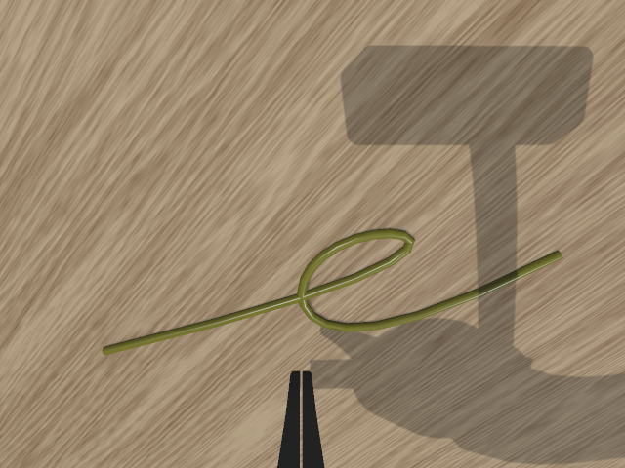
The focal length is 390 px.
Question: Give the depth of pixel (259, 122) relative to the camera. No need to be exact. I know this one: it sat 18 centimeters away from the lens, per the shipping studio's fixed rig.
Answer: 18 centimeters

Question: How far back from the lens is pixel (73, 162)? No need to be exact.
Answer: 19 centimeters

